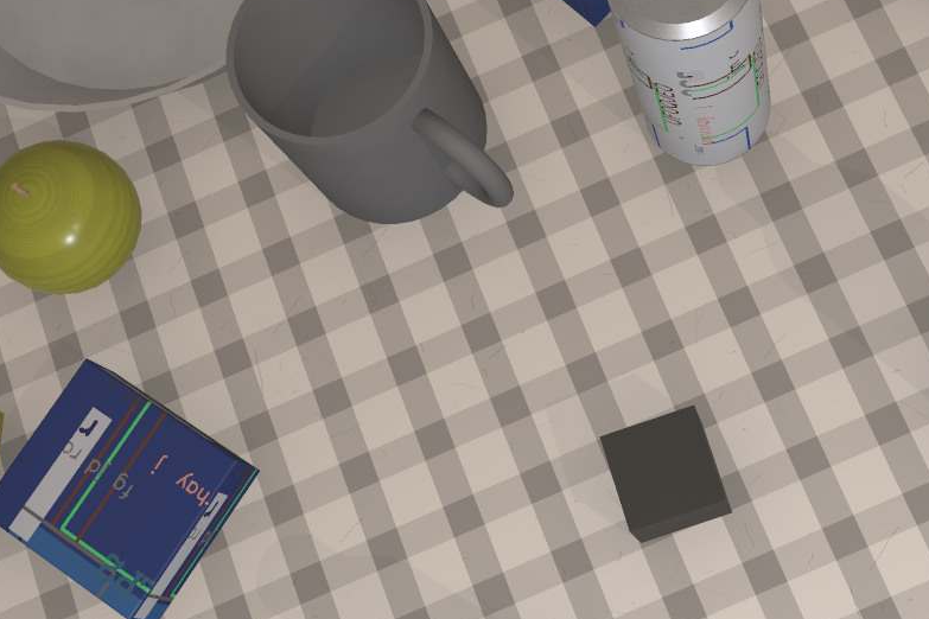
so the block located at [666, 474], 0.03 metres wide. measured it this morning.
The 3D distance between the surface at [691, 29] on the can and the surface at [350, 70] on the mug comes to 0.17 metres.
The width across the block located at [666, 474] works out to 0.03 metres.
